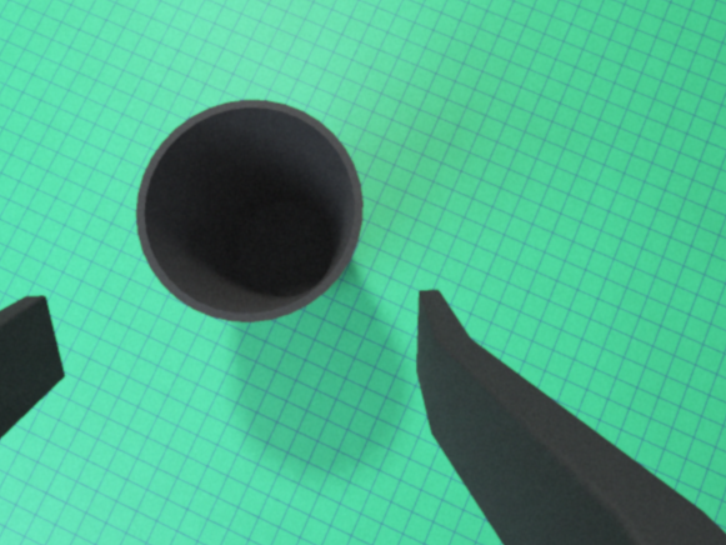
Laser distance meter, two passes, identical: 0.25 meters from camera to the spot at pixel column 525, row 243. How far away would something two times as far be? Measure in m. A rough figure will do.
0.5 meters
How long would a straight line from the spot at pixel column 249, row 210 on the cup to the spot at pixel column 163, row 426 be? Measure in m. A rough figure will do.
0.11 meters
